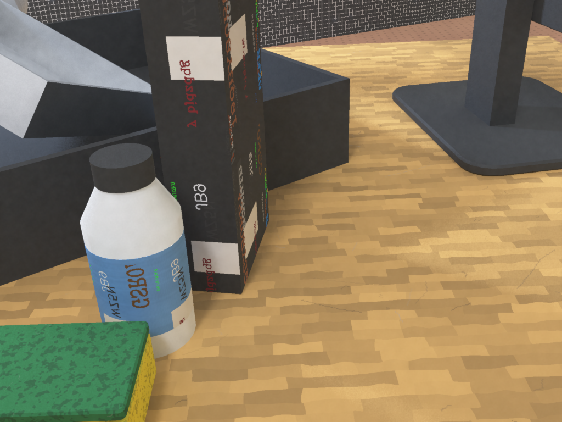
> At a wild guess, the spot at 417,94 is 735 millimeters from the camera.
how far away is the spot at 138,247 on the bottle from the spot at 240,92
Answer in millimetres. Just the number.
108
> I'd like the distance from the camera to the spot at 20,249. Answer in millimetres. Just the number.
394
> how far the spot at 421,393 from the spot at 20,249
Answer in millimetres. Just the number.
260
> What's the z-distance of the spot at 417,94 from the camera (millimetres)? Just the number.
661
